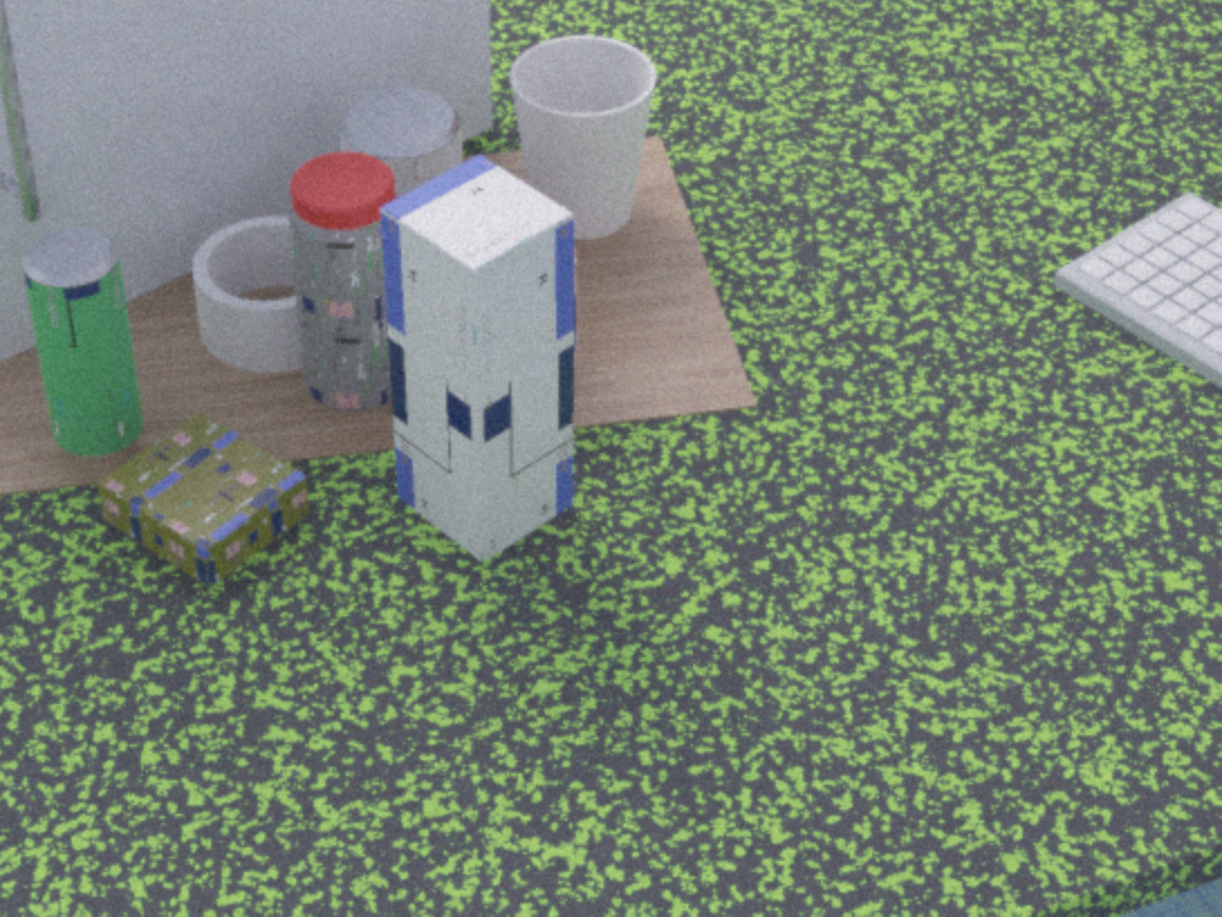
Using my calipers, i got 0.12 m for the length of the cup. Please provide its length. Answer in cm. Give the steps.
Physical size ≈ 12.0 cm (given)
There's nothing to calculate: the length is 12.0 cm.
